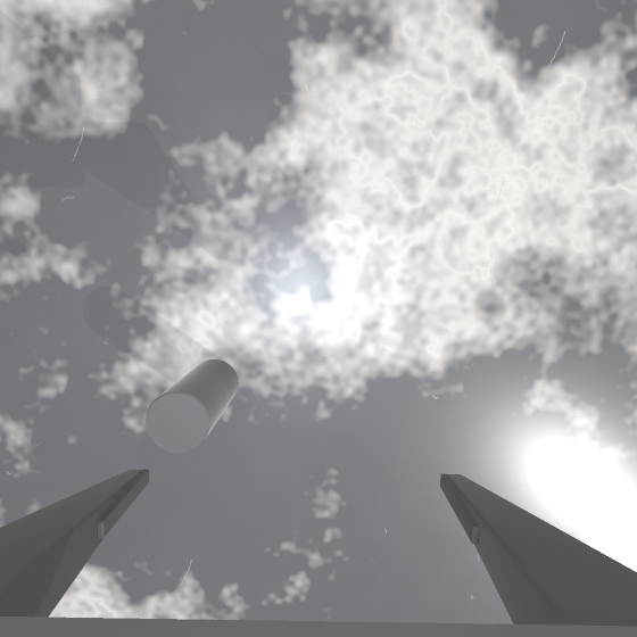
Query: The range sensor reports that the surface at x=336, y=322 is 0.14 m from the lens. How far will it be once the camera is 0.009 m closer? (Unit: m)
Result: That would be 0.131 m.
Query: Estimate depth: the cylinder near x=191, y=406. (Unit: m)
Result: Along the camera's viewing axis, the cylinder near x=191, y=406 is 0.104 m out.
